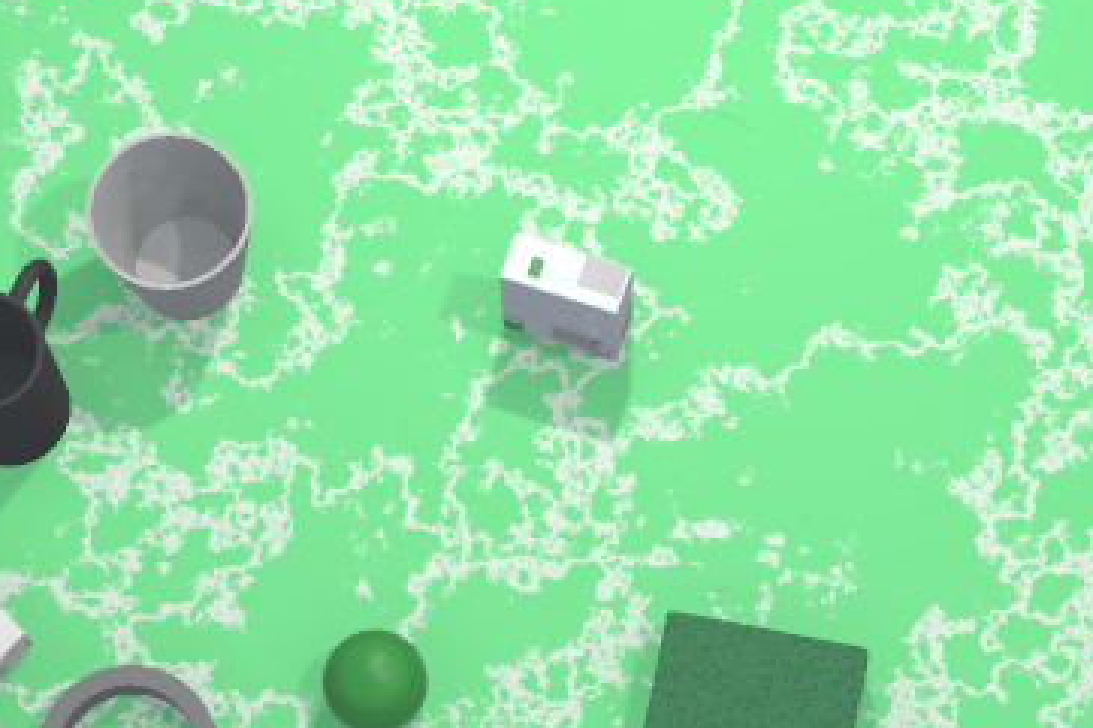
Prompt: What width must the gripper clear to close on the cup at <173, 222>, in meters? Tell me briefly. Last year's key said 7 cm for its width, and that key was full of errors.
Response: About 0.1 meters.

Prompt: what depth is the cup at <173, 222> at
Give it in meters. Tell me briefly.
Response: 2.28 meters or so.

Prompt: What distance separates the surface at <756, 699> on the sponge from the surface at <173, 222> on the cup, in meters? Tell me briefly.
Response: Just about 0.43 meters.

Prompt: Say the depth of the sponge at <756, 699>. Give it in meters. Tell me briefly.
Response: Somewhere near 2.16 meters.

